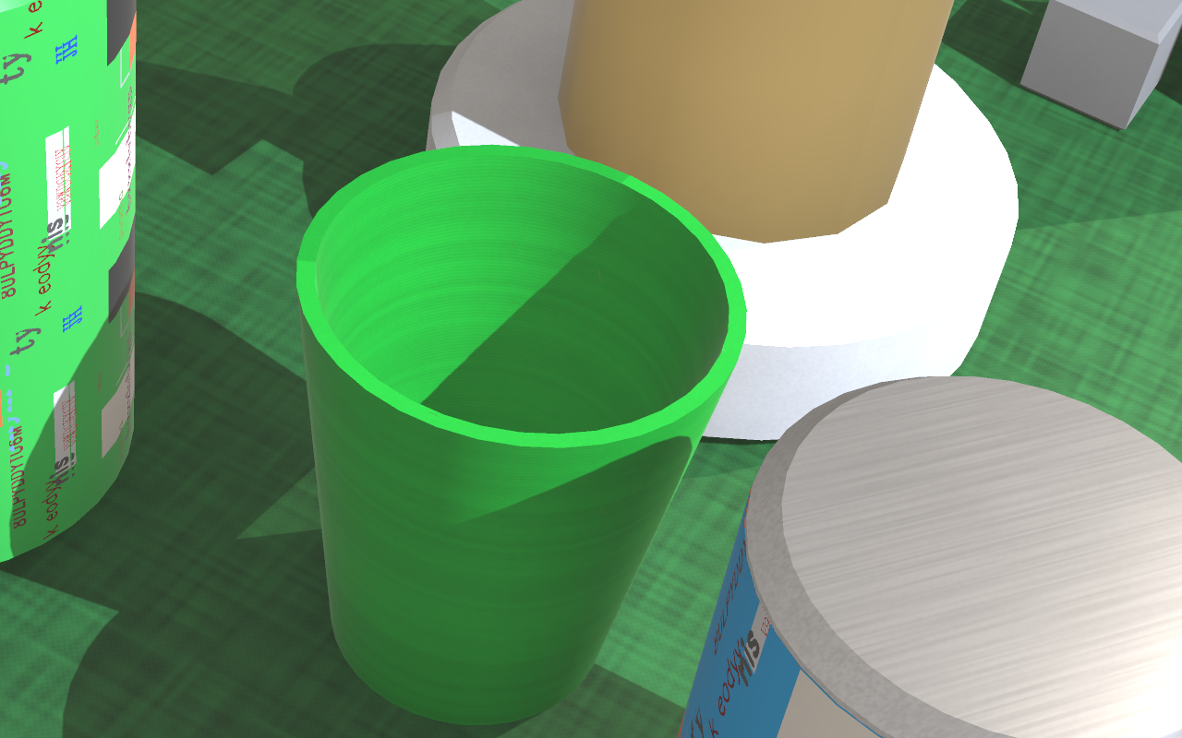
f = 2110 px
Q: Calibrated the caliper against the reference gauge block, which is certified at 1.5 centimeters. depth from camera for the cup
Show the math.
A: Physical size ≈ 6.8 cm
Edges: (314, 451), (713, 410)
Size in the image = √((713 - 314)² + (451 - 410)²) = 401 px
Depth = focal length × physical size / size in the image = 2110 × 6.8 / 401 = 35.8 cm
